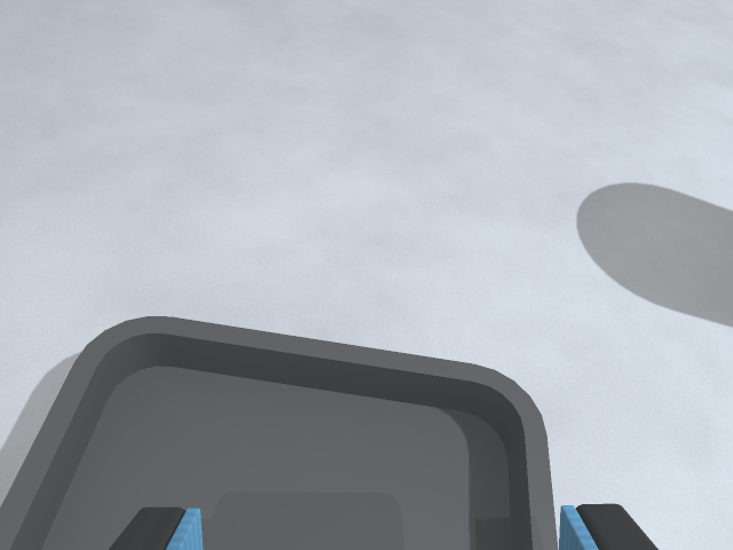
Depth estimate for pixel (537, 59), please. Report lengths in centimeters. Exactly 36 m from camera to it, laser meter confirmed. Roughly 36 centimeters. The 36 m figure must have the wrong number or unit.
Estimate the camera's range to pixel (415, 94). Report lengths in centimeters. roughly 32 centimeters
